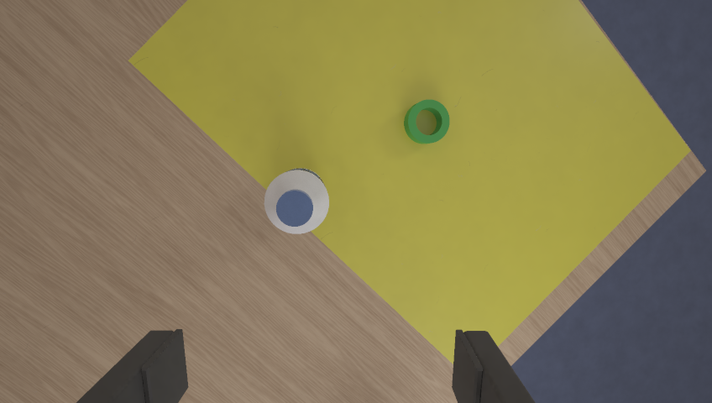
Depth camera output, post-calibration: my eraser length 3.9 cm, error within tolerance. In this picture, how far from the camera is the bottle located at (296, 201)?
28 cm
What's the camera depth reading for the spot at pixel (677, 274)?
135 cm
